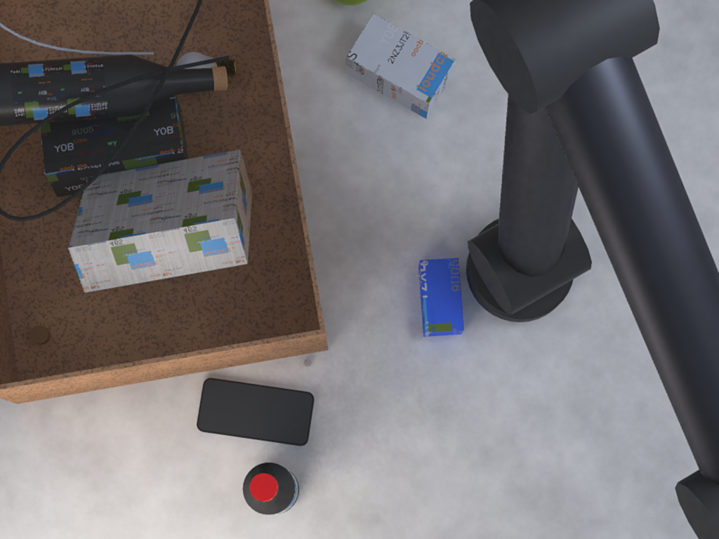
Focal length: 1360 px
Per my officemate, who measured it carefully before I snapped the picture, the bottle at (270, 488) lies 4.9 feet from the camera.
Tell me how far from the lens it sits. 4.9 feet
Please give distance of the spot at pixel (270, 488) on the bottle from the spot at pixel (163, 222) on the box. 1.1 feet
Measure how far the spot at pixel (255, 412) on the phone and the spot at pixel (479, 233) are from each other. 1.2 feet
